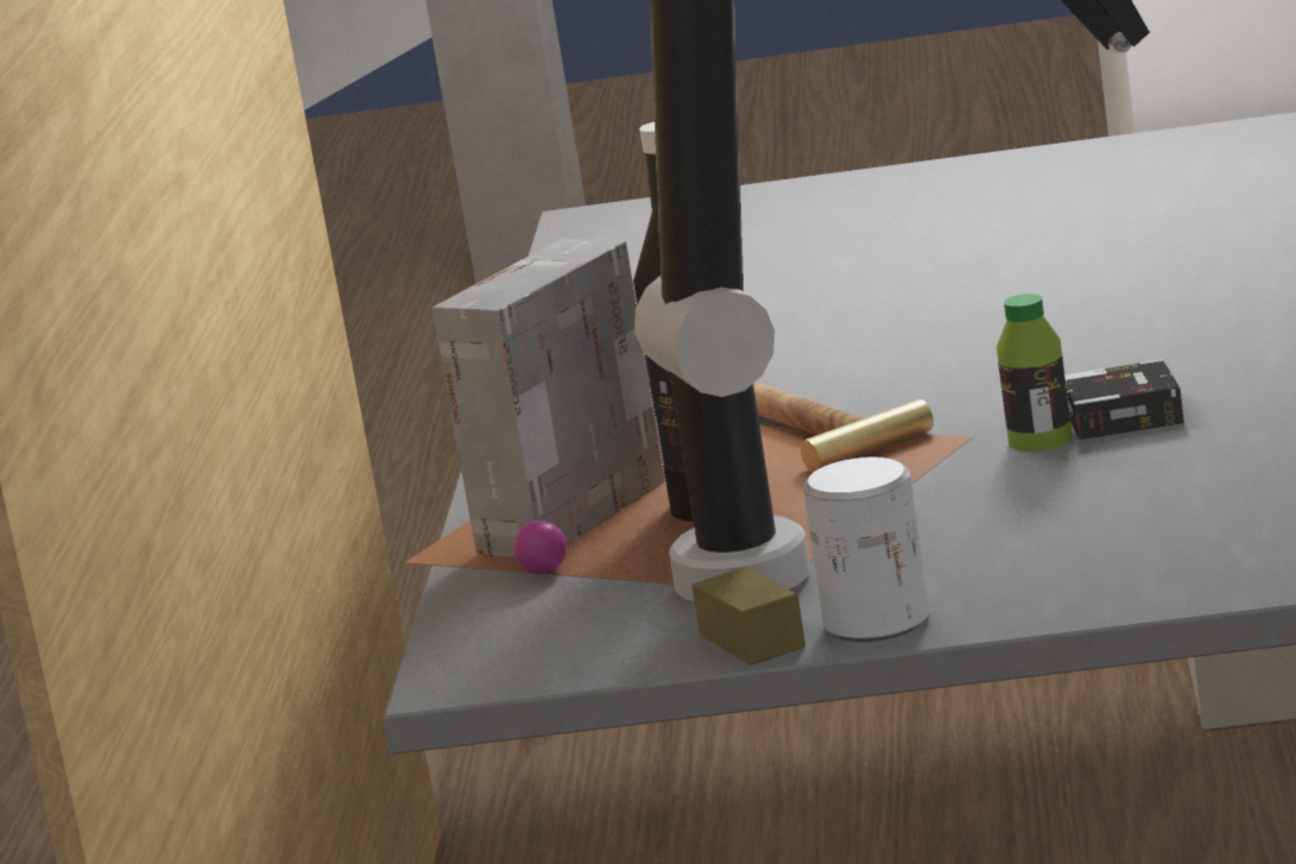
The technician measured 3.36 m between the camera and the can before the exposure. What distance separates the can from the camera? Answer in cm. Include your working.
Depth ≈ 336.0 cm (given)
No estimate is needed, so the answer is 336.0 cm.
